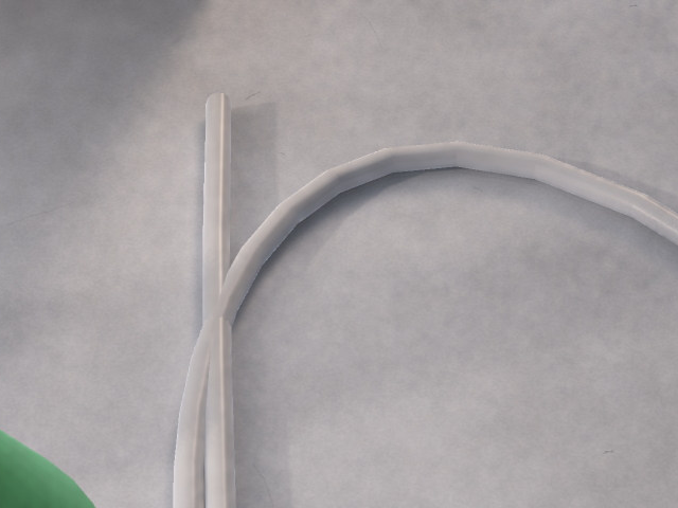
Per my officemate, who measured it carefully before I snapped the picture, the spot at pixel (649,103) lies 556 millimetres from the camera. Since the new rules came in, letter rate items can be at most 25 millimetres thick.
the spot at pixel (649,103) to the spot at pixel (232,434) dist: 168 millimetres
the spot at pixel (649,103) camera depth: 556 millimetres
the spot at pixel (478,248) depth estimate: 509 millimetres
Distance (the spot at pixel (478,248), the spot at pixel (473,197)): 20 millimetres
